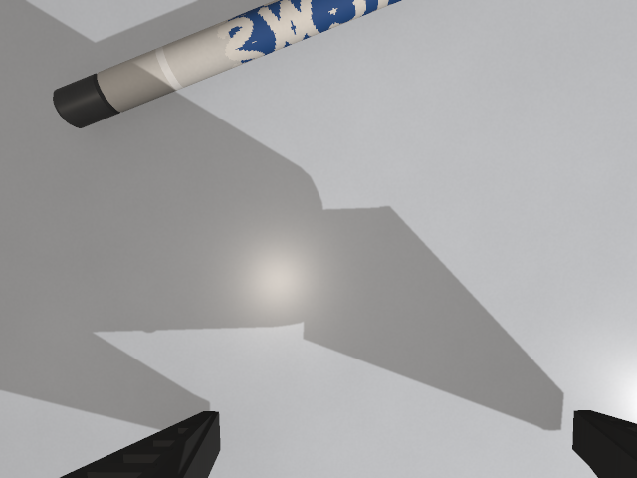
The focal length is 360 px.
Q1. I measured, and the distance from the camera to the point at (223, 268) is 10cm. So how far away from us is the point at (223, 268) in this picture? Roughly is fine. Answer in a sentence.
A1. The distance between the lens and the point at (223, 268) is 10cm.

